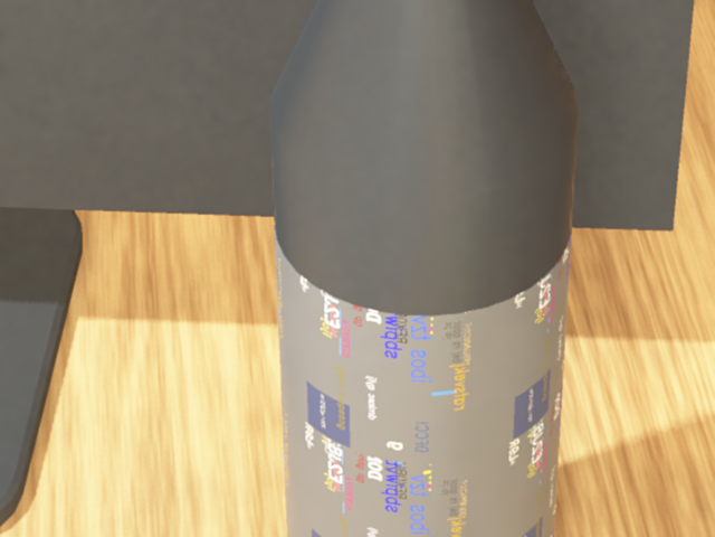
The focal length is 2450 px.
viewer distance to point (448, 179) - 57 centimeters
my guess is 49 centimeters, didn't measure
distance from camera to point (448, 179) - 57 centimeters
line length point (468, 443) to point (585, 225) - 14 centimeters
